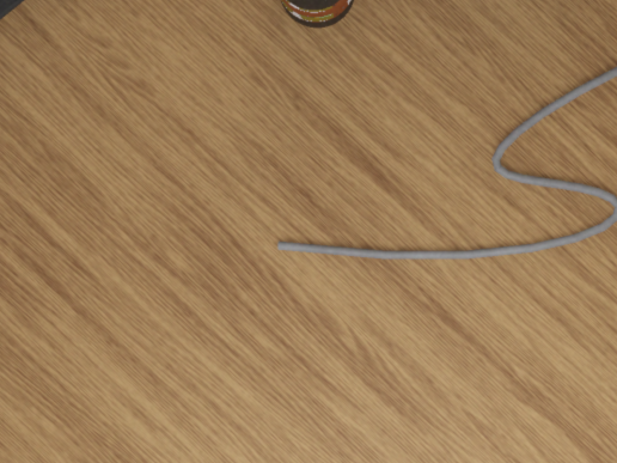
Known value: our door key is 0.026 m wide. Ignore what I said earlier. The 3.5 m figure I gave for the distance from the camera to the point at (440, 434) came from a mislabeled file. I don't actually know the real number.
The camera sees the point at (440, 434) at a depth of 2.98 m.
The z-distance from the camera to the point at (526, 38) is 3 m.
